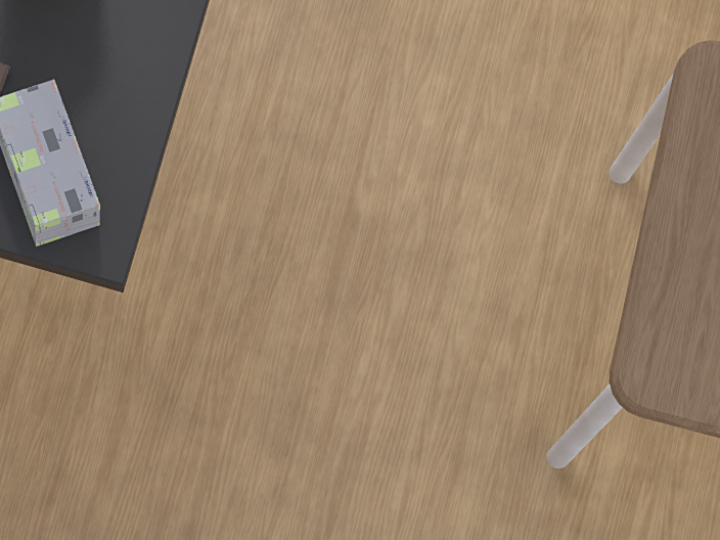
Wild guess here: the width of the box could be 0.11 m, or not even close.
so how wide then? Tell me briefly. About 0.07 m across.
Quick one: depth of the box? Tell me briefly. About 2.5 m from the camera.
